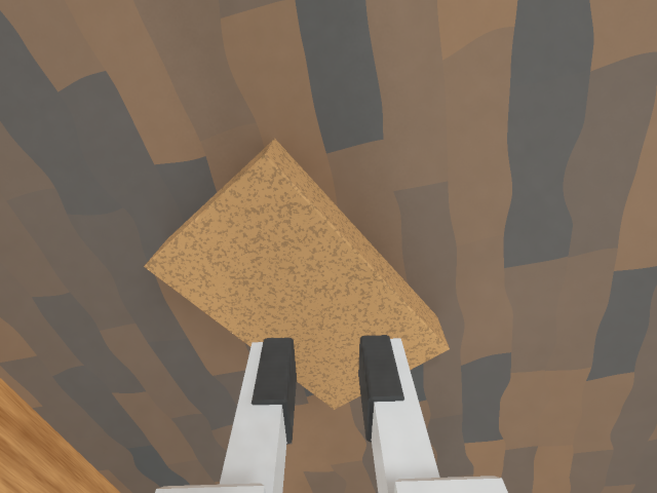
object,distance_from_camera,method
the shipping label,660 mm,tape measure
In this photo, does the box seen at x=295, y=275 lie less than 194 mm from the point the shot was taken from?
Yes.
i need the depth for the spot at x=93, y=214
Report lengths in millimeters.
171
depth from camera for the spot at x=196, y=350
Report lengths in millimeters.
218
